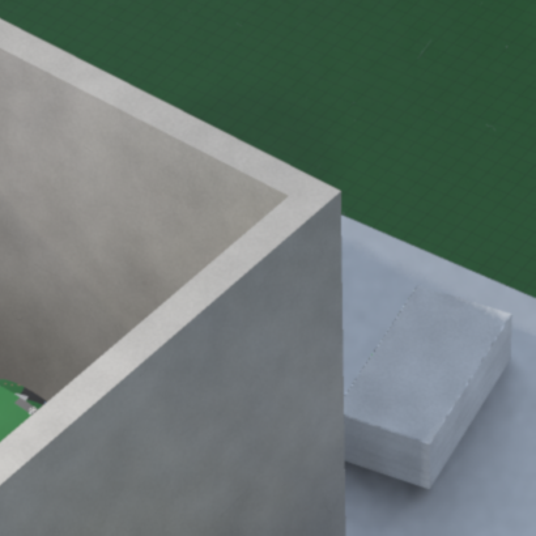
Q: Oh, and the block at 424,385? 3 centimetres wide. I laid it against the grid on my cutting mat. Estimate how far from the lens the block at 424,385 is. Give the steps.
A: Physical size: about 3.0 cm (from the question)
Opposite edges: (373, 352), (474, 415)
Apparent size = sqrt((474 - 373)^2 + (415 - 352)^2) = 119 px
Focal length: about 3540 px
Distance = focal length * physical size / apparent size = 3540 * 3.0 / 119 = 89.2 cm
